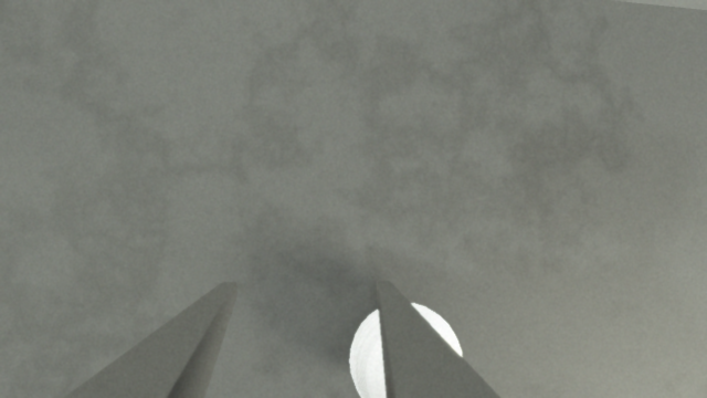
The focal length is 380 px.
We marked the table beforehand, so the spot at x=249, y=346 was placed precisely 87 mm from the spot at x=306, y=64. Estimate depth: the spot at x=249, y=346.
approx. 113 mm
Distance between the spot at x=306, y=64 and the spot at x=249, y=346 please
87 mm
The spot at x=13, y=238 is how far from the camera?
approx. 105 mm
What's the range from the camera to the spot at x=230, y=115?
approx. 115 mm
